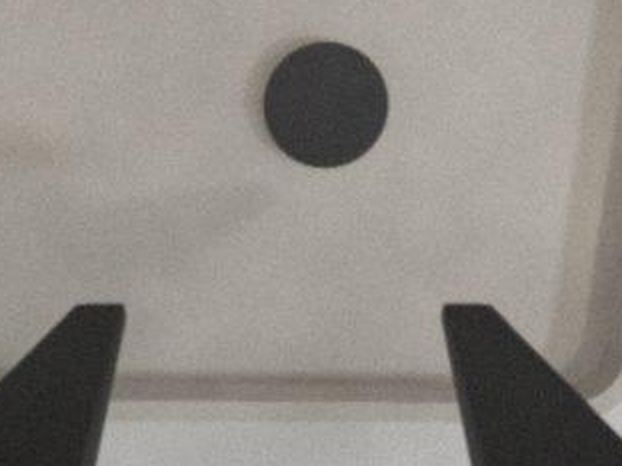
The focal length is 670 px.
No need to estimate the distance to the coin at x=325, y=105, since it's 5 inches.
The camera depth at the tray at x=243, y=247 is 5 inches.
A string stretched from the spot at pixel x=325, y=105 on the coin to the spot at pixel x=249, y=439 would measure 3 inches.
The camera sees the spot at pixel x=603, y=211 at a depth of 6 inches.
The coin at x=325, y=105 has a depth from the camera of 5 inches.
